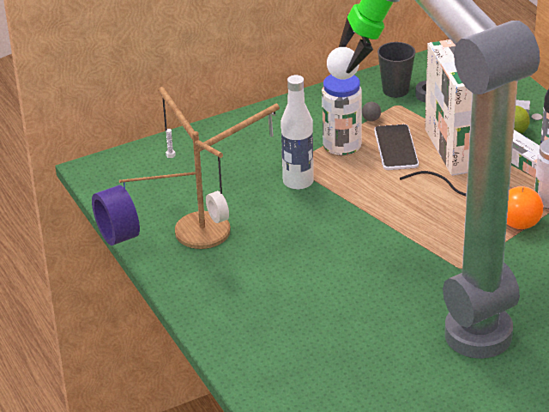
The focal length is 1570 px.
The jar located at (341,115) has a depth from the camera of 10 ft.
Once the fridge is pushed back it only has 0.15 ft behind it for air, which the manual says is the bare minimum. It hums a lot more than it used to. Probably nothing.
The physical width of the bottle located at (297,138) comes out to 0.2 ft.
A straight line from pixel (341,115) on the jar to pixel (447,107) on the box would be 0.7 ft long.
